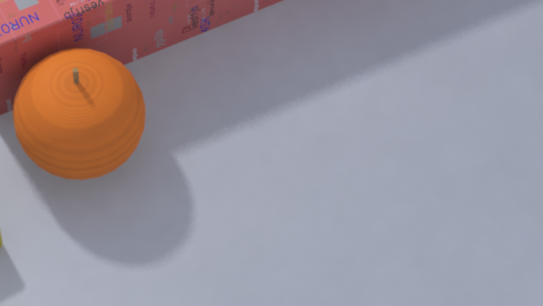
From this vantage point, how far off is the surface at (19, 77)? About 915 mm.
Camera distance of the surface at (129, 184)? About 919 mm.
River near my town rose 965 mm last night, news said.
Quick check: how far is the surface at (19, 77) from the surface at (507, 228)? About 238 mm.
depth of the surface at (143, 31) About 934 mm.
